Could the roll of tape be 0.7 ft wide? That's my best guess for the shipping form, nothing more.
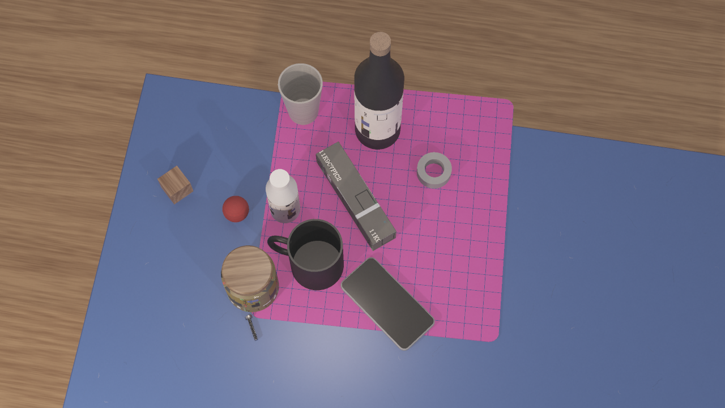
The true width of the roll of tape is 0.2 ft.
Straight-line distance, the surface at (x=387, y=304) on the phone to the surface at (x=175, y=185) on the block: 1.3 ft.
